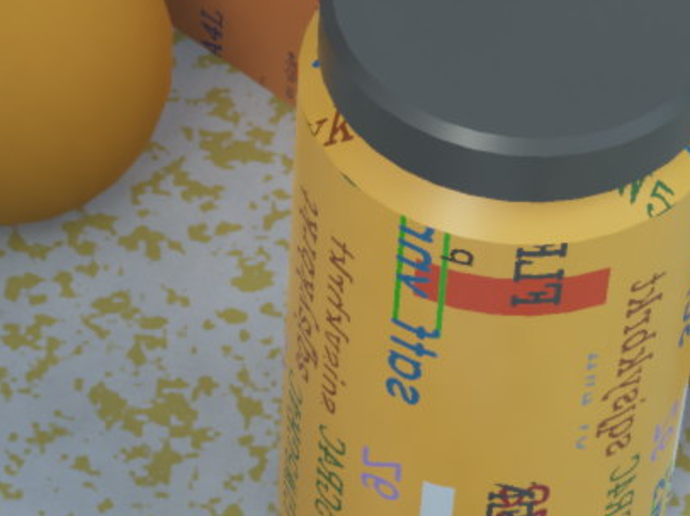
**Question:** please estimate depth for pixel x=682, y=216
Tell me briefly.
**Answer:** Around 26.3 inches.

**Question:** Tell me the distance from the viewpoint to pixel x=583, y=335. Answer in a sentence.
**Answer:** It's about 26.6 inches away.

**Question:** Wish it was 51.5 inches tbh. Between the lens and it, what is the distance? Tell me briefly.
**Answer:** Close to 26.6 inches.

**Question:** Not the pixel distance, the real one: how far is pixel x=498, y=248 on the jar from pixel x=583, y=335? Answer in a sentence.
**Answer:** They're about 1.1 inches apart.

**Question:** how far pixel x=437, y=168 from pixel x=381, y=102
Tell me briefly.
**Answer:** Just about 0.5 inches.

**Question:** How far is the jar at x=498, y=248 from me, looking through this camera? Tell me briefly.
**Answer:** Roughly 25.8 inches from the viewpoint.

